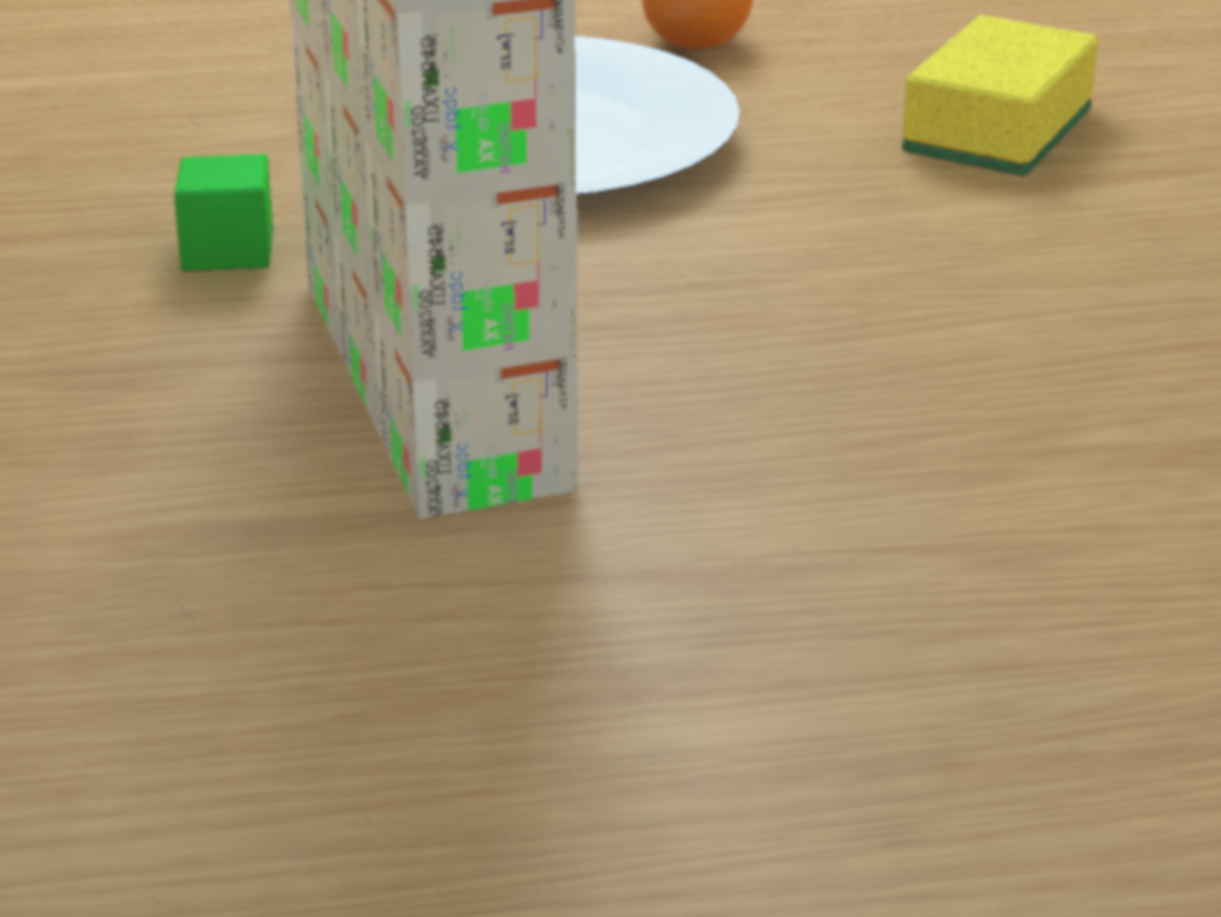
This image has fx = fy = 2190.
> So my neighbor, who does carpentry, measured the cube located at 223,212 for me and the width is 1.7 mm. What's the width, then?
That 1.7 mm doesn't fit this picture. I'd estimate 41 mm.
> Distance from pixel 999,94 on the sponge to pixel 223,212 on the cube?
369 mm
